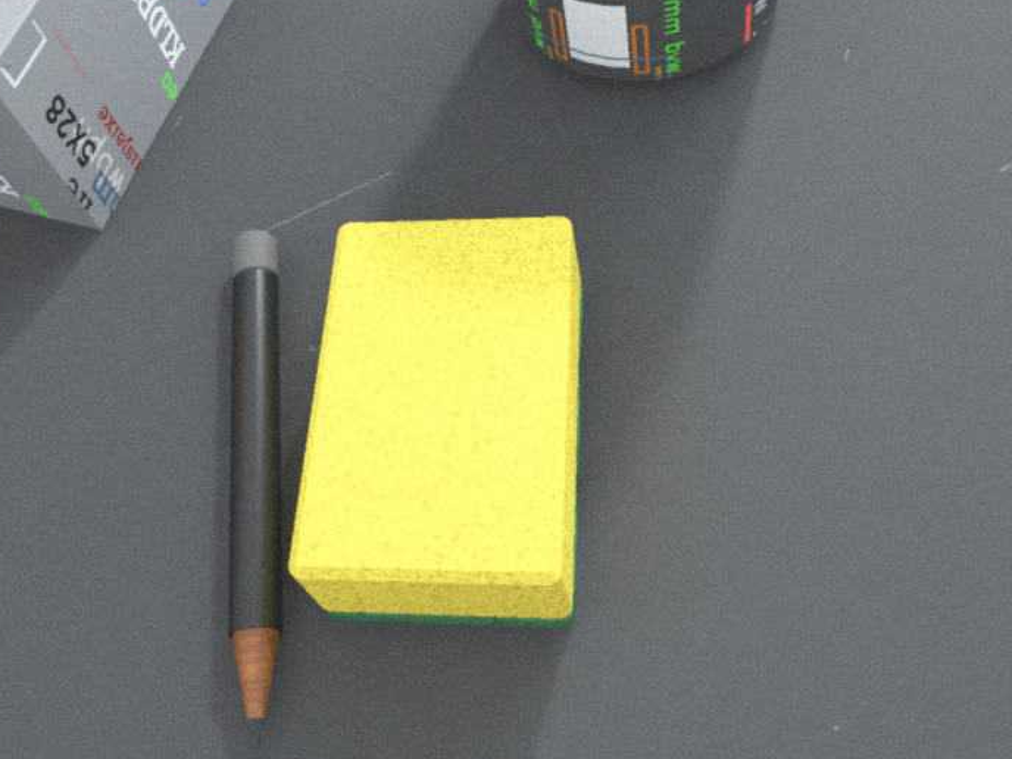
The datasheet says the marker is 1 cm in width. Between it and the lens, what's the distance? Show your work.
True size = 1.0 cm (from the question)
Opposite edges: (230, 490), (280, 490)
Apparent size = 280 - 230 = 50 px
Focal length ≈ 1210 px
Distance = focal length * true size / apparent size = 1210 * 1.0 / 50 = 24.2 cm
